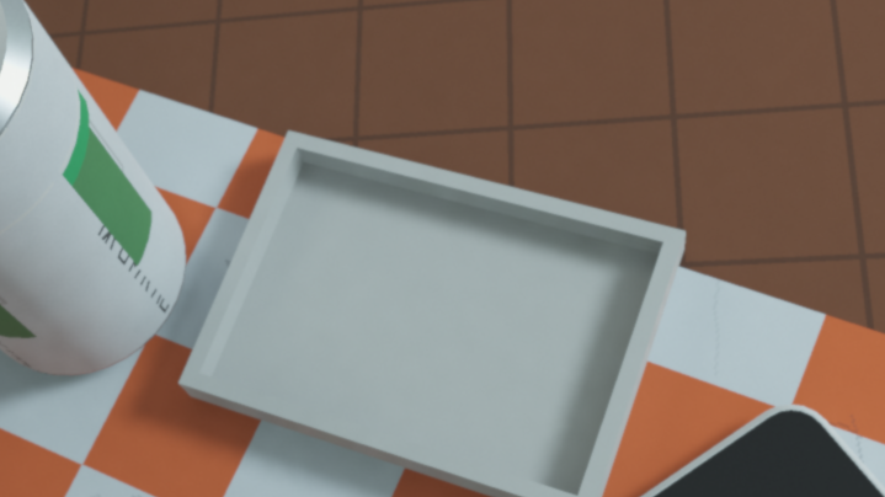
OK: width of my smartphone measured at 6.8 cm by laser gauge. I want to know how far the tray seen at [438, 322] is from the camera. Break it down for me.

Physical span ~ 8.5 cm
Edges: (383, 459), (477, 179)
Apparent span = sqrt((477 - 383)**2 + (459 - 179)**2) = 295 px
Focal length ~ 1340 px
Distance from the camera = focal length * physical span / apparent span = 1340 * 8.5 / 295 = 38.6 cm
